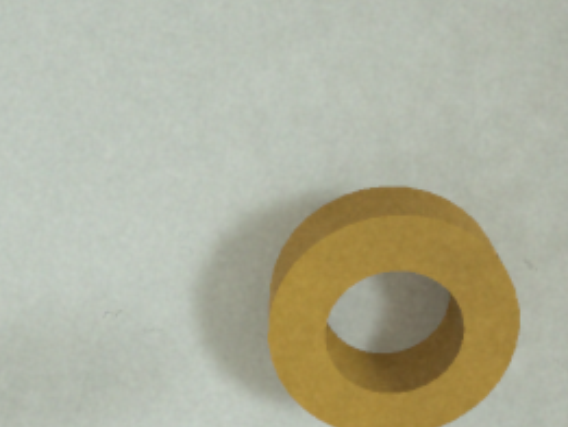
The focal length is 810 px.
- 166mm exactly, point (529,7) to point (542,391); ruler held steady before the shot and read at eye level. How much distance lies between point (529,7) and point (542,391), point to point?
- 166mm.
